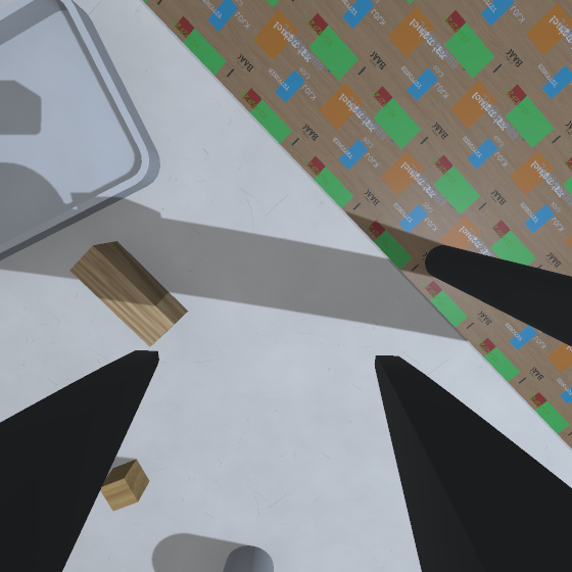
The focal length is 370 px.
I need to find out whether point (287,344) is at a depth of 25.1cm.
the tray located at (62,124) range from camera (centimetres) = 29.5
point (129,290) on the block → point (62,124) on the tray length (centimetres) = 14.7
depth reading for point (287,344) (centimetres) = 33
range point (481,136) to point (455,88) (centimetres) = 13.4
